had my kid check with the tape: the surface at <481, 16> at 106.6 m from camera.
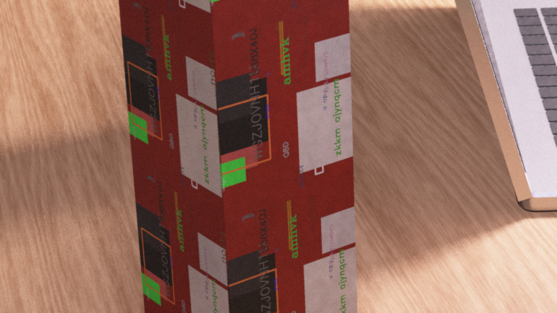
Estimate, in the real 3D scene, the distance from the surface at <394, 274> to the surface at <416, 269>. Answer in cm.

About 1.2 cm.

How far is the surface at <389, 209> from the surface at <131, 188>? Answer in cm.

About 15.2 cm.

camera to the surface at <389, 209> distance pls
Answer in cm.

About 96.5 cm.

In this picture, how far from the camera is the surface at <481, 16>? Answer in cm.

106.6 m can't be right. It looks like about 106.6 cm.

